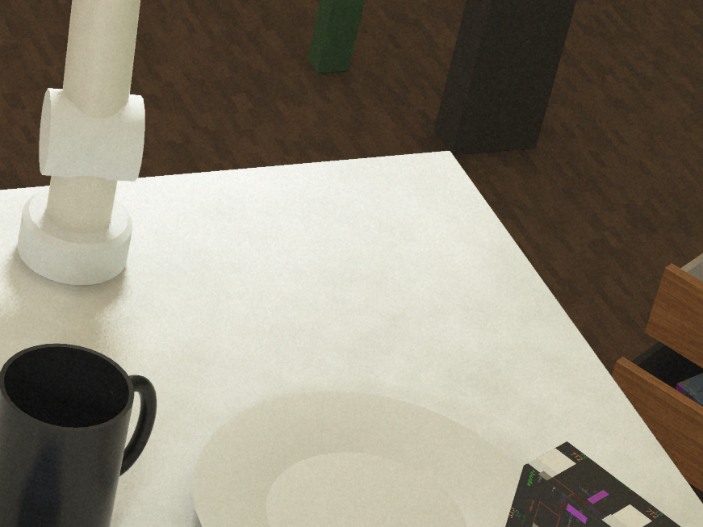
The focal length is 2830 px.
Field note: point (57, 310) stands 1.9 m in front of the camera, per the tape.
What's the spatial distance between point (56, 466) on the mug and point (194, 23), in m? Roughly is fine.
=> 2.3
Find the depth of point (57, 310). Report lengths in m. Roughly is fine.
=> 1.9
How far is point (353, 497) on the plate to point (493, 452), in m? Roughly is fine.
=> 0.1
